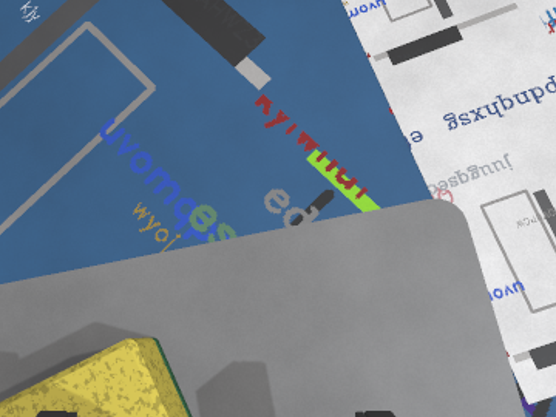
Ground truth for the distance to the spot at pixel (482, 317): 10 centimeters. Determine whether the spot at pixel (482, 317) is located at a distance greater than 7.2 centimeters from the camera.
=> yes
